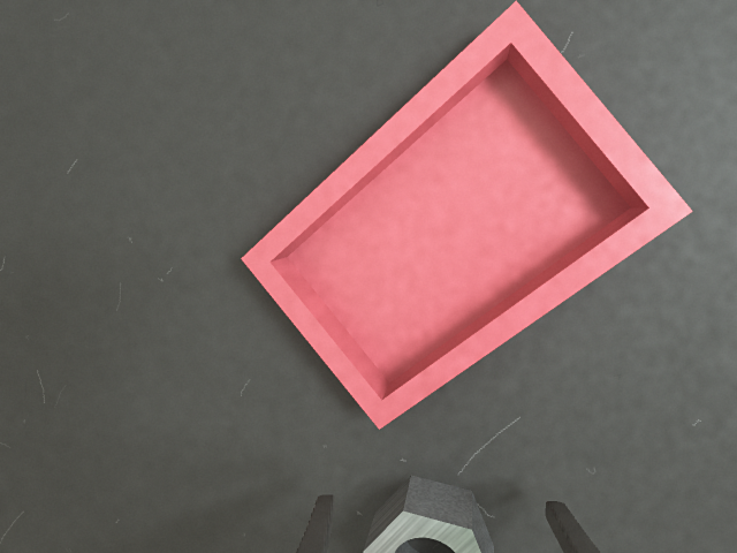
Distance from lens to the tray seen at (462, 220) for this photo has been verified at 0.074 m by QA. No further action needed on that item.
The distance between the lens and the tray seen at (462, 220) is 0.074 m.
